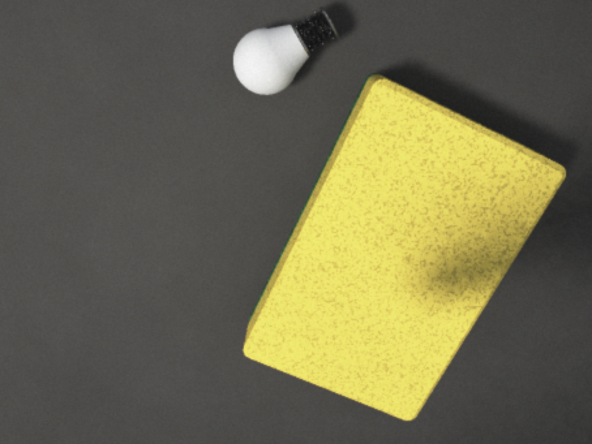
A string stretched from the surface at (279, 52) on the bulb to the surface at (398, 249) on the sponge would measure 7.7 cm.
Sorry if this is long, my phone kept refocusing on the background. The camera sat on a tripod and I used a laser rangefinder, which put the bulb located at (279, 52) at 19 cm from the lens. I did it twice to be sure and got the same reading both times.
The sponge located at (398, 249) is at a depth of 20.2 cm.
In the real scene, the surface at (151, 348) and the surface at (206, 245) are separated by 5.2 cm, point to point.
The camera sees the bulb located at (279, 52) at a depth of 19 cm.
